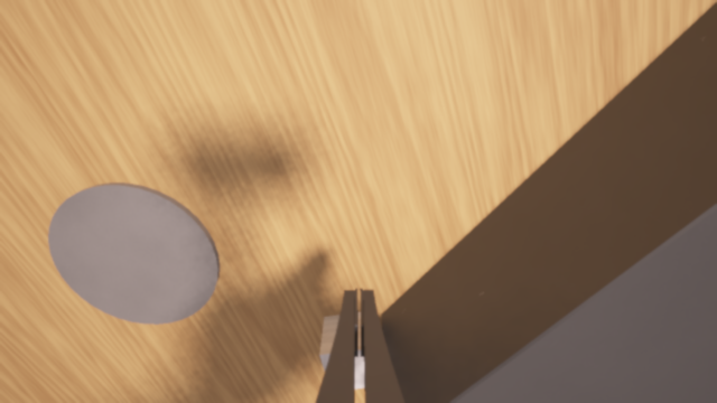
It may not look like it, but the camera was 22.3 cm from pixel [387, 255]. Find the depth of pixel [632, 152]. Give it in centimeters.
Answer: approximately 15.2 cm
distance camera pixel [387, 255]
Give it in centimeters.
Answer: 22.3 cm
